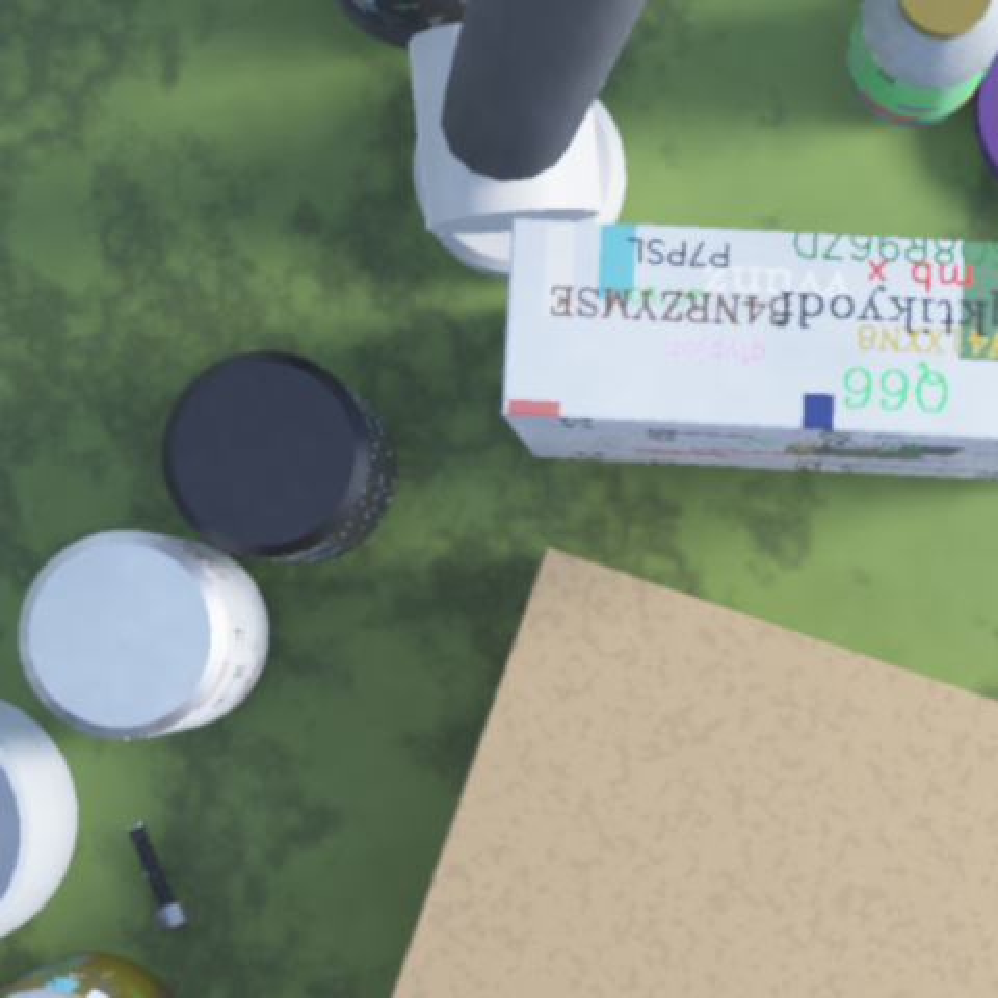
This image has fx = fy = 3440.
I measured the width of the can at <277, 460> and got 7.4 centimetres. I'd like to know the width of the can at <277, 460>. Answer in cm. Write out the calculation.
Physical size ≈ 7.4 cm (from the question)
There's nothing to calculate: the width is 7.4 cm.
